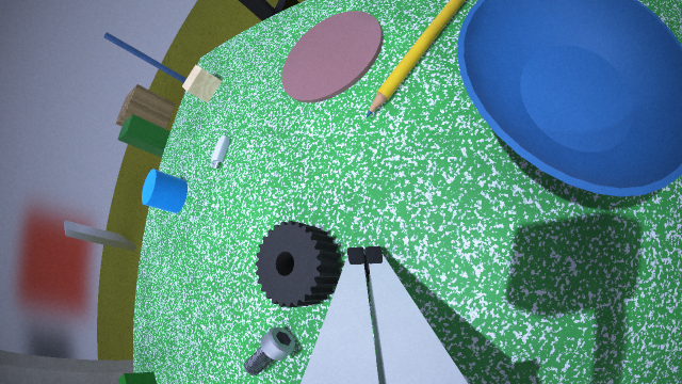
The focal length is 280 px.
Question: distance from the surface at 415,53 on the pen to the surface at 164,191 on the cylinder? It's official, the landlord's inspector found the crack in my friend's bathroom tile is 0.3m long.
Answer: Around 0.25m, point to point.

